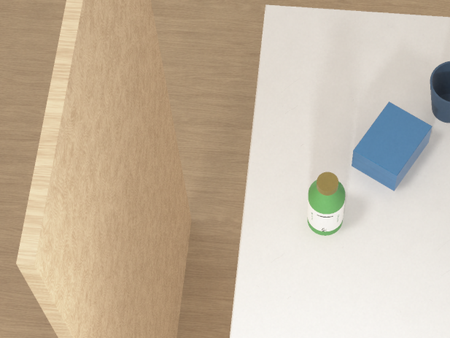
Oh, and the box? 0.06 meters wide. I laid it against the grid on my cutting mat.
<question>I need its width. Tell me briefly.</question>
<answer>For the box, the width is 0.06 meters.</answer>
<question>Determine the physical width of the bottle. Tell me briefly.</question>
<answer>In reality, the bottle is 0.04 meters wide.</answer>
